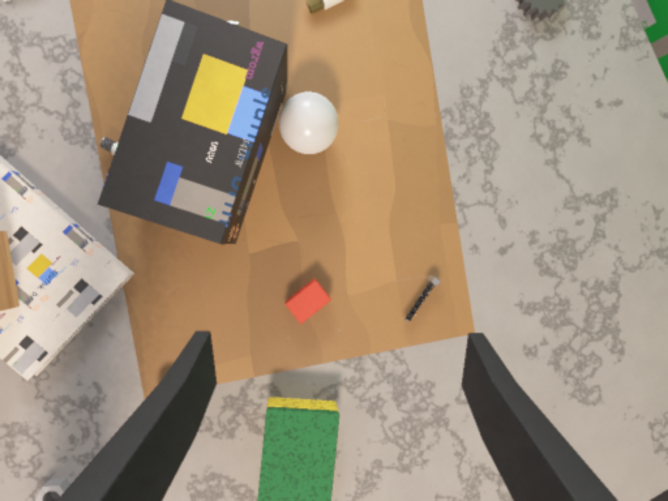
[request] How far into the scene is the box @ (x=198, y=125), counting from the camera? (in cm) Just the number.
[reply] 34.1
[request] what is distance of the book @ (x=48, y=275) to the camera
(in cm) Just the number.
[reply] 41
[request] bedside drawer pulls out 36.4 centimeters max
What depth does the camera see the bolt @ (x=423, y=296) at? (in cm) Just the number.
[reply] 45.4
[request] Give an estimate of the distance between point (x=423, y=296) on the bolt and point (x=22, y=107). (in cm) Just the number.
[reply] 43.2
